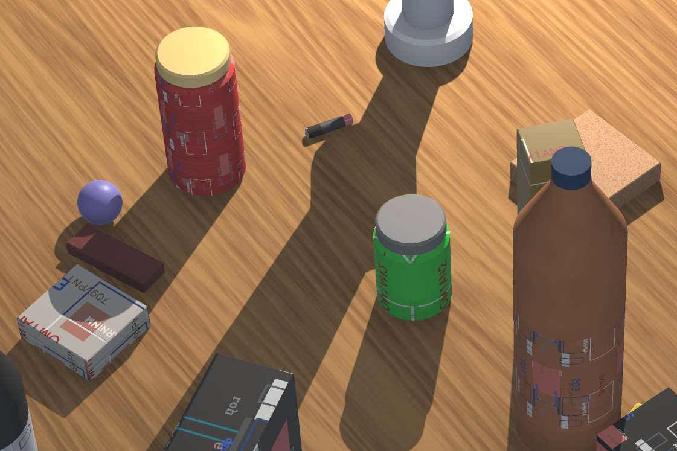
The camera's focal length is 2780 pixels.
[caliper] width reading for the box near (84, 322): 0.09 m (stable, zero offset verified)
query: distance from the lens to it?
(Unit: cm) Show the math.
Real span = 9.0 cm (given)
Opposite edges: (41, 295), (125, 348)
Span in pixels = √((125 - 41)² + (348 - 295)²) = 99 px
Distance = focal length · real span / span in pixels = 2780 · 9.0 / 99 = 252.7 cm
